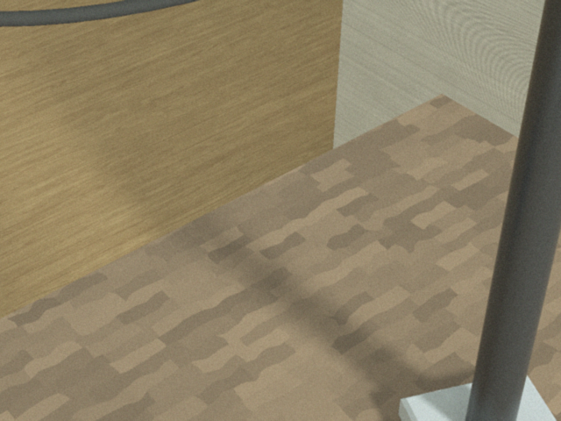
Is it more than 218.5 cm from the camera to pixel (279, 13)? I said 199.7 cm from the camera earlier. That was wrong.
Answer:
Yes.
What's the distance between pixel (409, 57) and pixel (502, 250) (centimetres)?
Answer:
75.8
